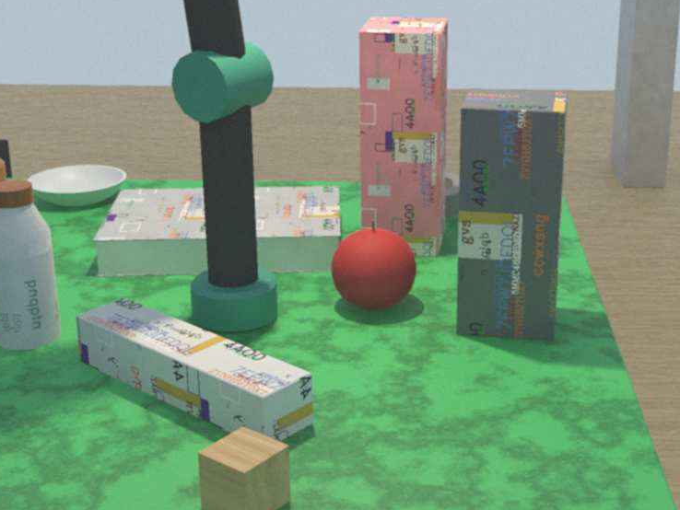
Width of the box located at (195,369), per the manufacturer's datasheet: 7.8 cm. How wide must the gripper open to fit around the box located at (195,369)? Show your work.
Physical size ~ 7.8 cm (as stated)
There's nothing to calculate: the width is 7.8 cm.
